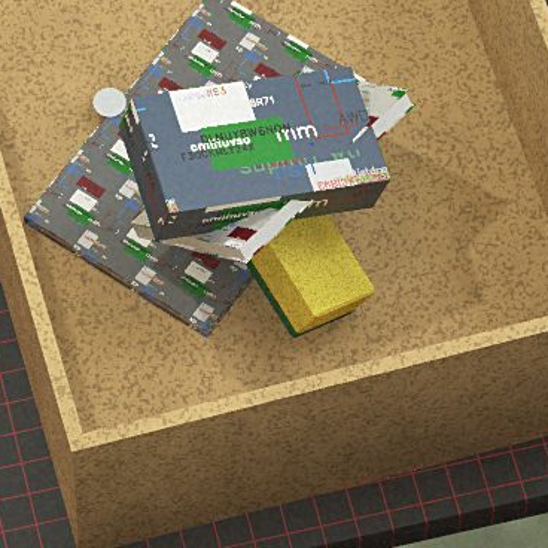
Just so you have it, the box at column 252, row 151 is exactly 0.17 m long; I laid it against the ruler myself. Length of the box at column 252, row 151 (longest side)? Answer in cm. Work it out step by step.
True span = 17.0 cm (your figure)
There's nothing to calculate: the length is 17.0 cm.
